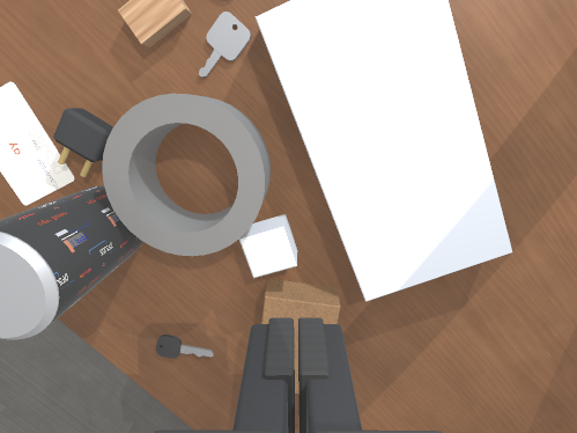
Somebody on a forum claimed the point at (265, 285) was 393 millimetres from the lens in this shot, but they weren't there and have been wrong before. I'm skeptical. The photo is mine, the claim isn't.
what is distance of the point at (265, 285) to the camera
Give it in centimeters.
around 32 cm
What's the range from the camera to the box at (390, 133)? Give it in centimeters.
around 24.9 cm
